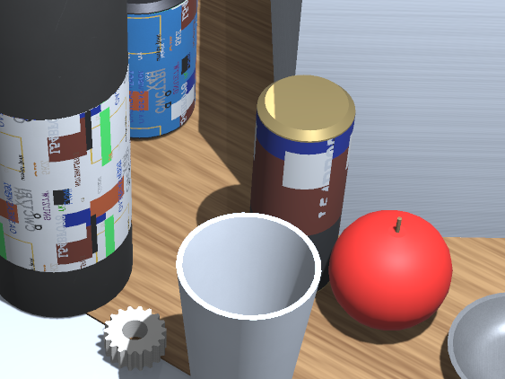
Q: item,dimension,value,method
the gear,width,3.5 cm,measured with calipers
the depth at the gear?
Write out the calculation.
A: Physical span ≈ 3.5 cm, as given
Edges: (104, 338), (166, 338)
Span in pixels = 166 - 104 = 62 px
Focal length ≈ 1390 px
Distance = focal length × physical span / span in pixels = 1390 × 3.5 / 62 = 78.5 cm
